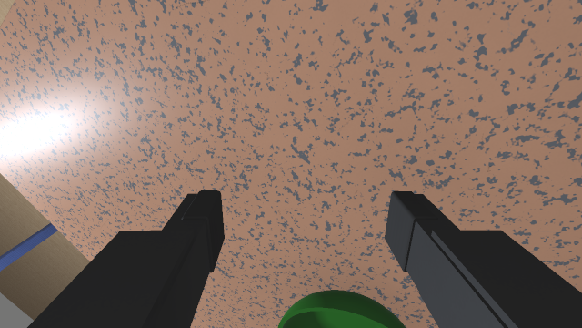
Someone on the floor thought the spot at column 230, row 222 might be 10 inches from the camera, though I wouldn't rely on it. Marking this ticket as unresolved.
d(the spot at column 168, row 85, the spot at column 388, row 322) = 7 inches
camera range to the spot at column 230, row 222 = 8 inches
